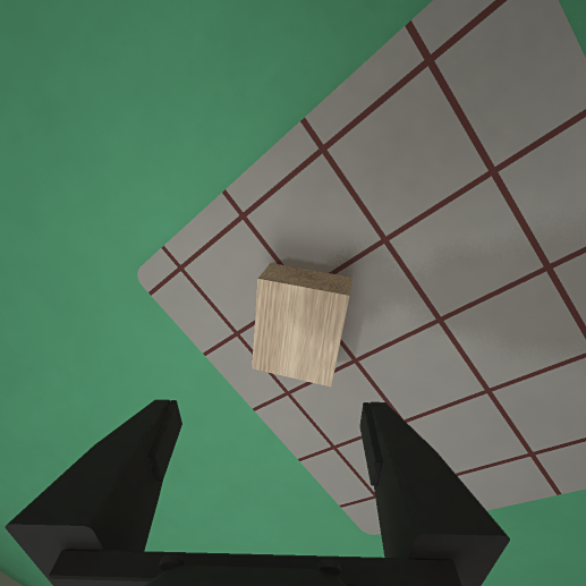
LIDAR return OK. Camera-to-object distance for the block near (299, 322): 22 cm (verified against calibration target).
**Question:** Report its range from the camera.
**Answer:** 22 cm

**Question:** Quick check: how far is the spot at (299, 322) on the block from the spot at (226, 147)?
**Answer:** Approximately 12 cm

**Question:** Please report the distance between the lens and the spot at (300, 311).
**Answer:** Approximately 22 cm

